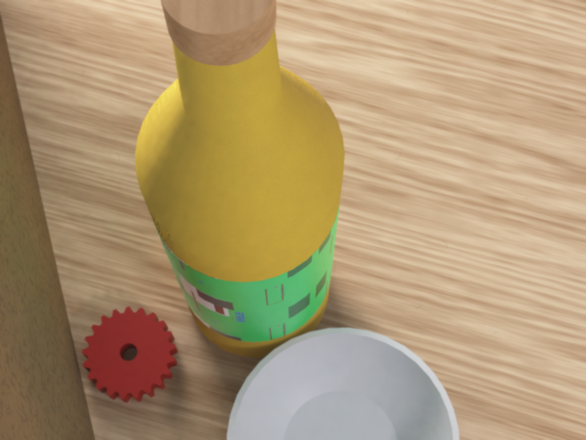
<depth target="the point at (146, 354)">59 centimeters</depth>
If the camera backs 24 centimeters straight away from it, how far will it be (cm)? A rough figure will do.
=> 83 centimeters
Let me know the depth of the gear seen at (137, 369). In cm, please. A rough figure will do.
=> approx. 59 centimeters
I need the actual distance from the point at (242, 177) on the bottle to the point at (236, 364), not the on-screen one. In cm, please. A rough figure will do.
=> approx. 25 centimeters
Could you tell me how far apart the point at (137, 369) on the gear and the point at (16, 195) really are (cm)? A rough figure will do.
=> approx. 12 centimeters
